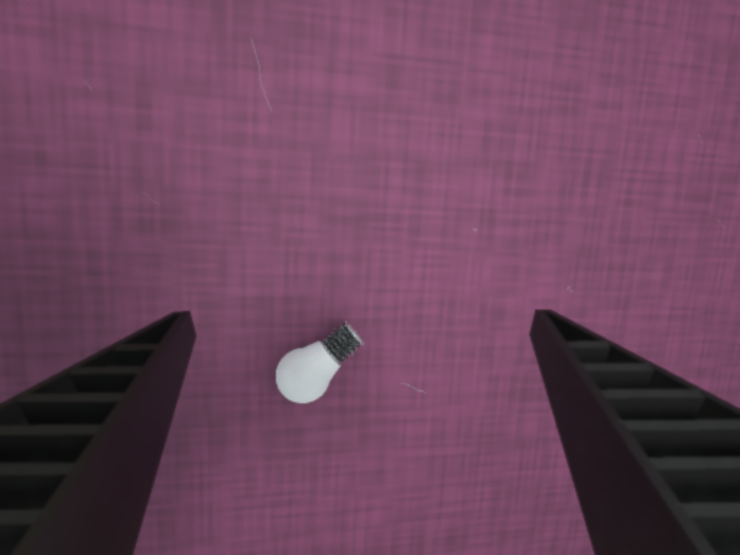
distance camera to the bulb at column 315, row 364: 9.9 in
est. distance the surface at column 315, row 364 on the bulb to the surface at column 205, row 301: 2.6 in
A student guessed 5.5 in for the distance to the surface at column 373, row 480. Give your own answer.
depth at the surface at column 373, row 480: 11.7 in
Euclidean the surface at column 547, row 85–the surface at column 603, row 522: 10 in
